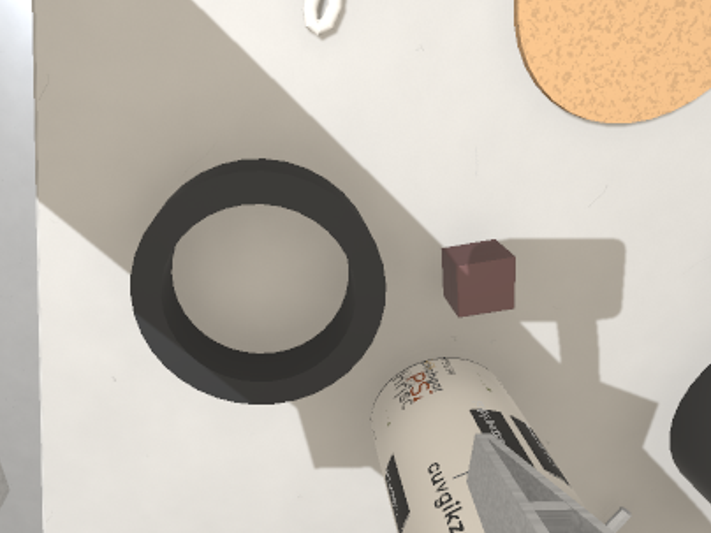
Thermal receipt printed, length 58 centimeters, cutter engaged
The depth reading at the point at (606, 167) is 23 centimeters.
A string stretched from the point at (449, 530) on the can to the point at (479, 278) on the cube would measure 9 centimeters.
